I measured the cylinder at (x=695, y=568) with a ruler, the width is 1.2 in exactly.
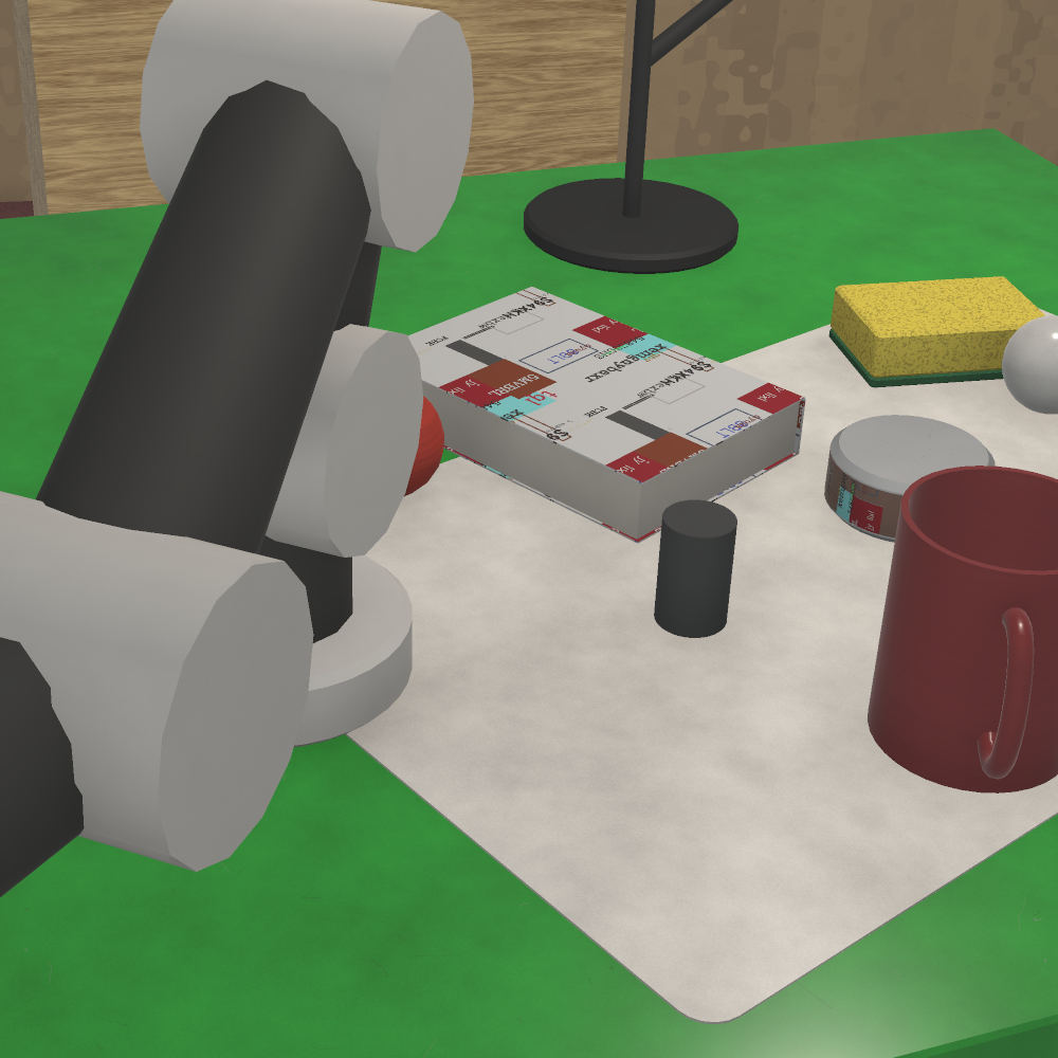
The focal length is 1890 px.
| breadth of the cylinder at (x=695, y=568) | 1.2 in |
